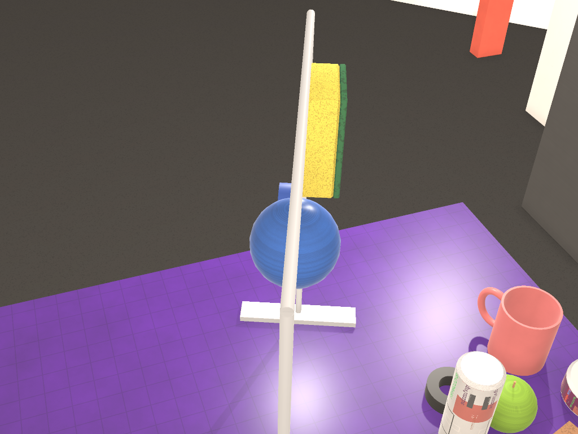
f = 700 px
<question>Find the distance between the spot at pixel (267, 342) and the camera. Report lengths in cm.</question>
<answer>94.5 cm</answer>
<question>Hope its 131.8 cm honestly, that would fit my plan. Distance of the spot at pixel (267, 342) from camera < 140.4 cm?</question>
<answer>Yes</answer>
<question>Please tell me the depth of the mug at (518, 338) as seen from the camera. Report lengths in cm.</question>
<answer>87.3 cm</answer>
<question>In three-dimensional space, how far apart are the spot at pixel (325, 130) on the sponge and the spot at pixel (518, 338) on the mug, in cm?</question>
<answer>42.1 cm</answer>
